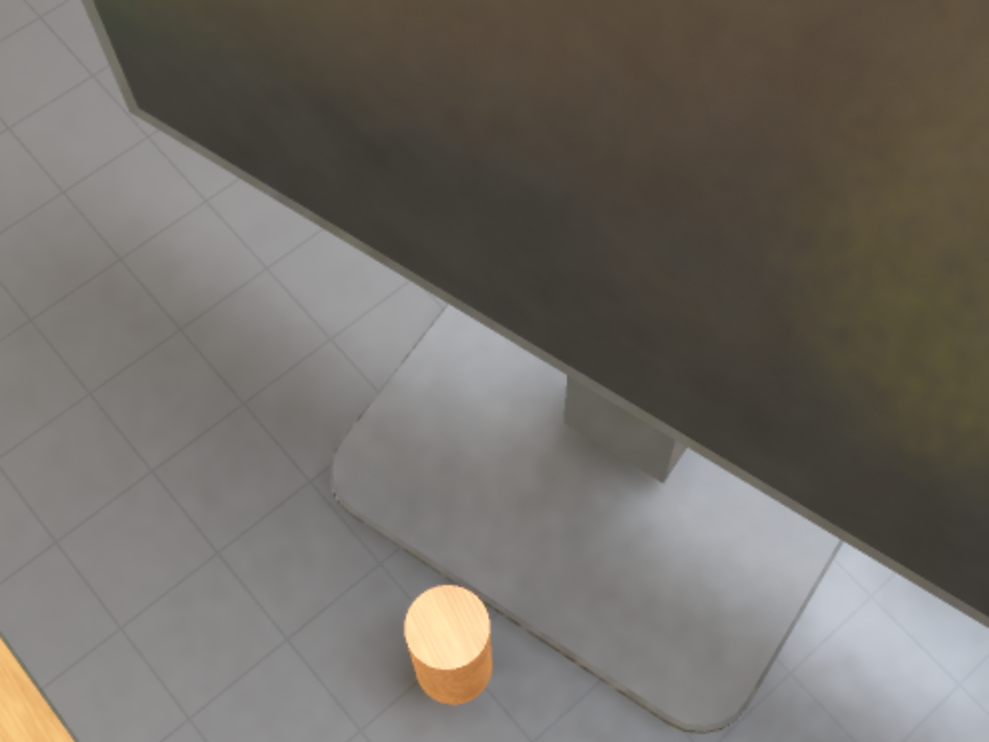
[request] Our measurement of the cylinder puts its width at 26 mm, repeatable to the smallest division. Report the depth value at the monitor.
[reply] ~338 mm.
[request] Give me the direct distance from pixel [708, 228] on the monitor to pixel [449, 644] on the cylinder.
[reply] ~177 mm.
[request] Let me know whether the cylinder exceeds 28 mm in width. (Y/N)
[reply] N.
